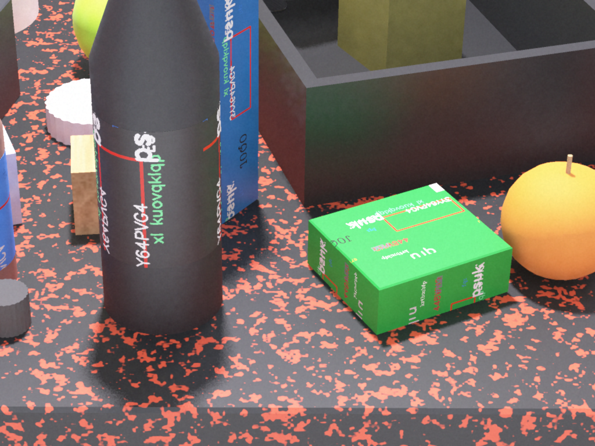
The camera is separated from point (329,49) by 1.033 m.
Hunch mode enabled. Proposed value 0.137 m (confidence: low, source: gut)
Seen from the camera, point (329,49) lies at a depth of 1.033 m.
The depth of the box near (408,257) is 0.787 m.
